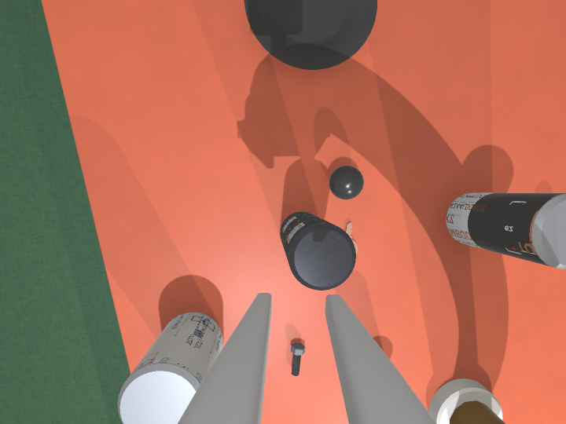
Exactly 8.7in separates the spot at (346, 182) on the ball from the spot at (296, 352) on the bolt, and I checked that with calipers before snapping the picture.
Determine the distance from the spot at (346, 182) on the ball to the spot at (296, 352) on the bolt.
8.7in.

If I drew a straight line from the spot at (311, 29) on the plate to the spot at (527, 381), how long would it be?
22in.

